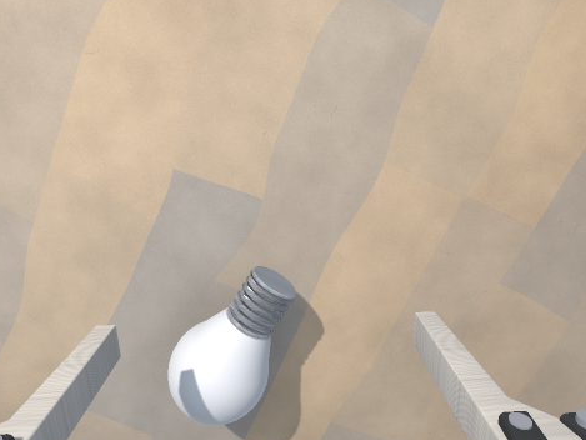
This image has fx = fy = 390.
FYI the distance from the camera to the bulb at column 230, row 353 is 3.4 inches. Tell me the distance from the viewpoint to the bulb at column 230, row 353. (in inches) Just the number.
3.4
